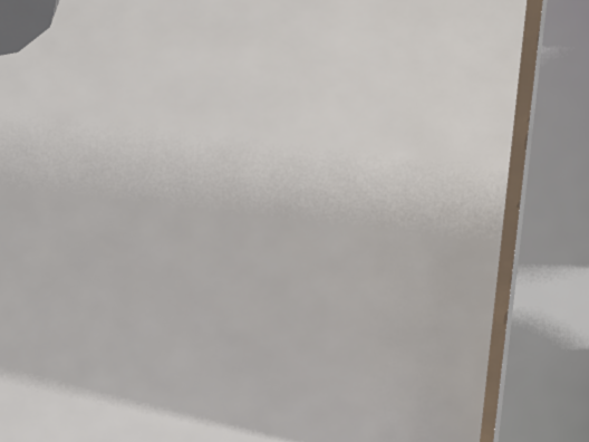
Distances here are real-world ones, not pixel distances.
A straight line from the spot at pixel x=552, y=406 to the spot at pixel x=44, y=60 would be 136.2 centimeters long.
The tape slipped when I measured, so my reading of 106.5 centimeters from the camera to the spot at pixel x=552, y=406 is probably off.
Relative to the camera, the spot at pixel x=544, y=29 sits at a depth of 114.8 centimeters.
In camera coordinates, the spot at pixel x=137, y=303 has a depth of 213.3 centimeters.
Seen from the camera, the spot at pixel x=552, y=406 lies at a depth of 101.7 centimeters.
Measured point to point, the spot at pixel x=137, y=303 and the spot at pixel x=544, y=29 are 103.4 centimeters apart.
